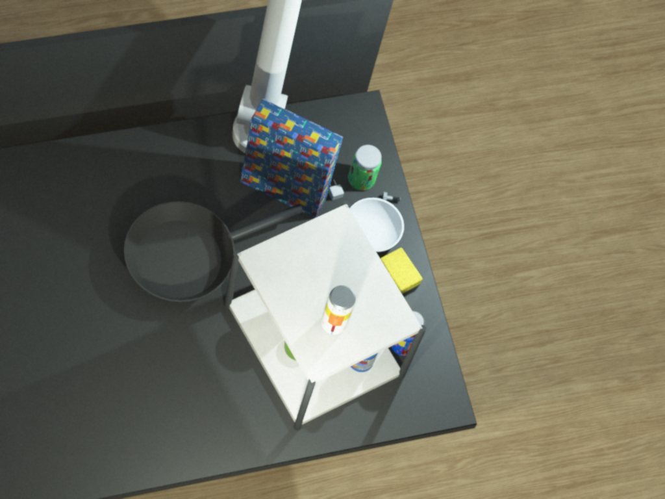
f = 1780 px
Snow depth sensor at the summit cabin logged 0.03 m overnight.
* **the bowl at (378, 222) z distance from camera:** 4 m
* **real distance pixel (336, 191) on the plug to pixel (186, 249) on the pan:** 0.36 m
